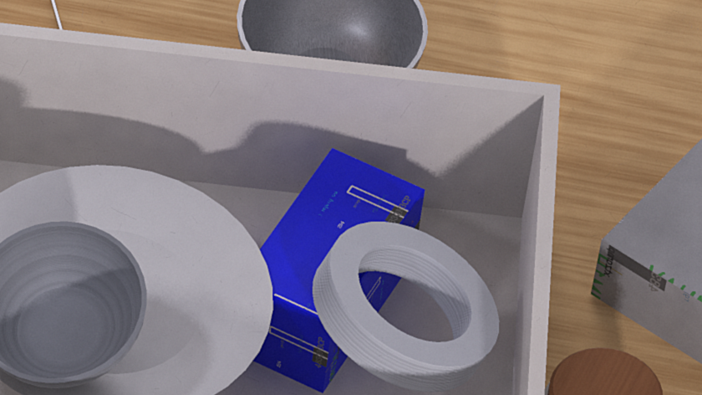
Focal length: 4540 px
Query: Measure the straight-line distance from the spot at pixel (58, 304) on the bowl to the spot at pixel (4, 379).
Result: Around 0.06 m.
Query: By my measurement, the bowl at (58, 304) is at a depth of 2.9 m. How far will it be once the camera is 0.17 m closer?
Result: 2.73 m.
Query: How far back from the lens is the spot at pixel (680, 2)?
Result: Around 3.25 m.
